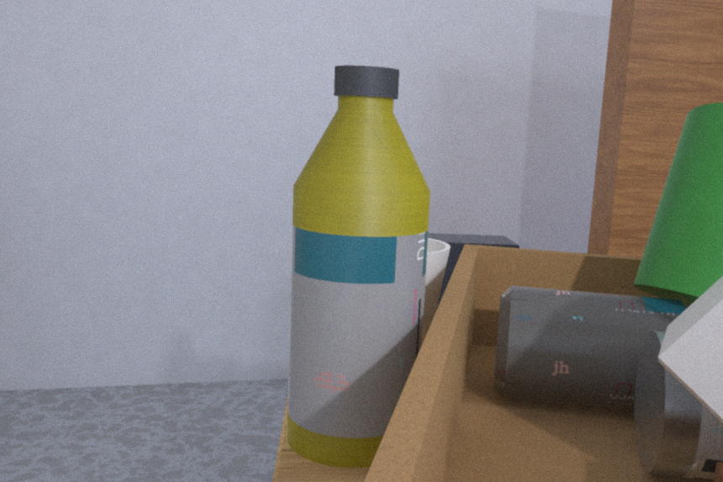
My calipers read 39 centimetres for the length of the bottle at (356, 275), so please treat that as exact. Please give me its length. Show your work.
Real size ≈ 39.0 cm (your figure)
Answer: 39.0 cm
